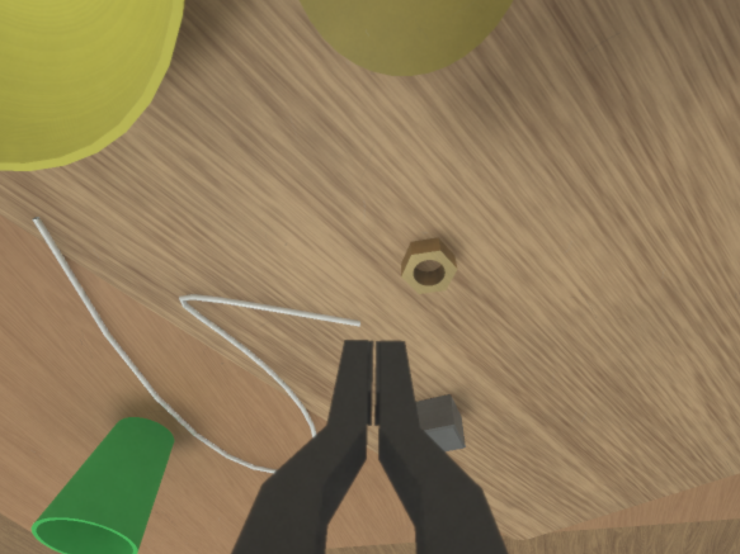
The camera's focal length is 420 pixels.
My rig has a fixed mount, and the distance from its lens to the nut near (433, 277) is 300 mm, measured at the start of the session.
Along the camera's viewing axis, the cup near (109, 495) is 363 mm out.
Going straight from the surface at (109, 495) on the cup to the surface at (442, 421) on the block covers 295 mm.
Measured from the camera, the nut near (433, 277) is 300 mm away.
